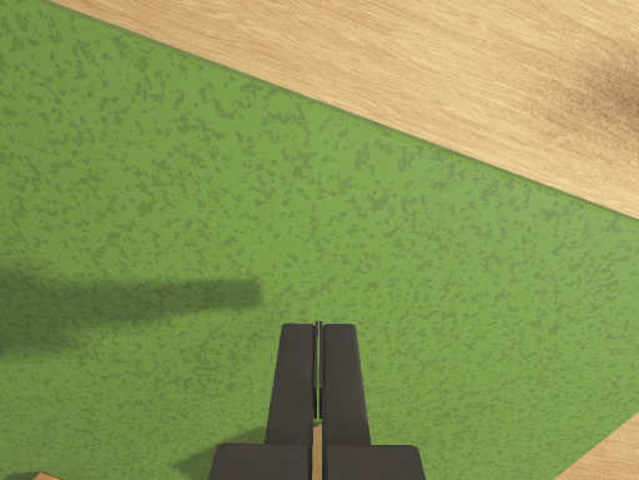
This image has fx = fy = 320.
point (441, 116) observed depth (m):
0.78
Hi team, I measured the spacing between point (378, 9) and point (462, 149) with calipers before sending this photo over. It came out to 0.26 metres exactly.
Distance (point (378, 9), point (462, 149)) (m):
0.26
